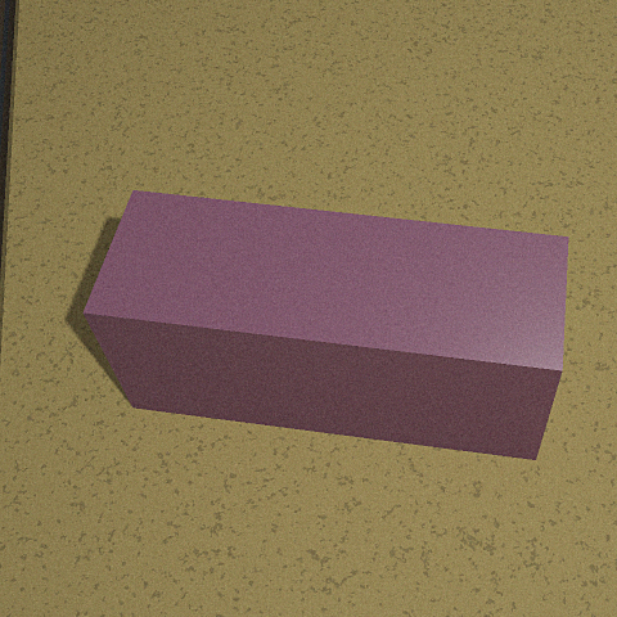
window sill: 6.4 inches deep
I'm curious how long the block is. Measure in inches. 3.8
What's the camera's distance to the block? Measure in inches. 7.1
